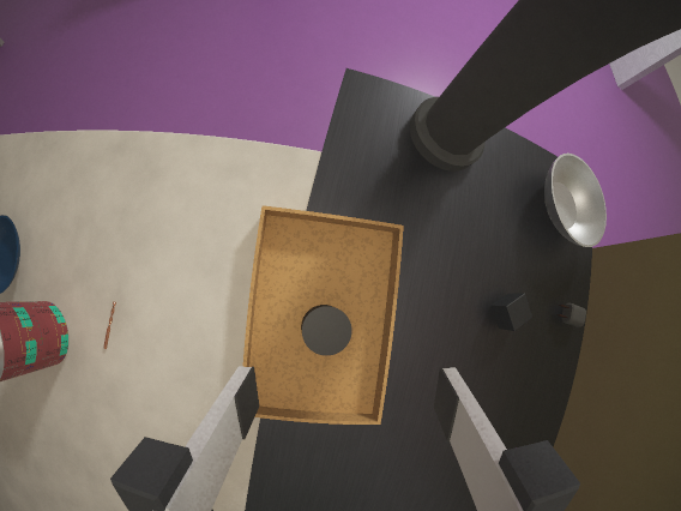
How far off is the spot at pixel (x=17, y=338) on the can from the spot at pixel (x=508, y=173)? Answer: roughly 55.6 centimetres
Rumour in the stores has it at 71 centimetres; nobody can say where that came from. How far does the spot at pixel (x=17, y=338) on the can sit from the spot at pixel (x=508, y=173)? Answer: roughly 55.6 centimetres
